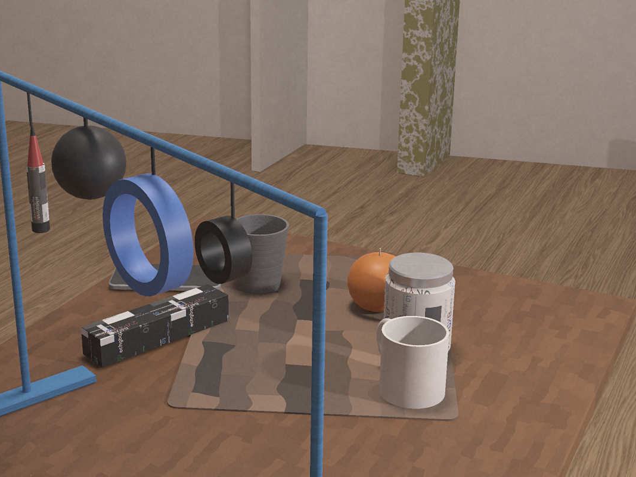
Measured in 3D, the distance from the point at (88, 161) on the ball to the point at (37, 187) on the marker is 146 millimeters.
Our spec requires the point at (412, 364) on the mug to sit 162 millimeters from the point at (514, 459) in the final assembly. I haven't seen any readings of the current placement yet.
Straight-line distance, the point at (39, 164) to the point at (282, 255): 489 millimeters.
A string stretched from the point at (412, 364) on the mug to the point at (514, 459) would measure 150 millimeters.
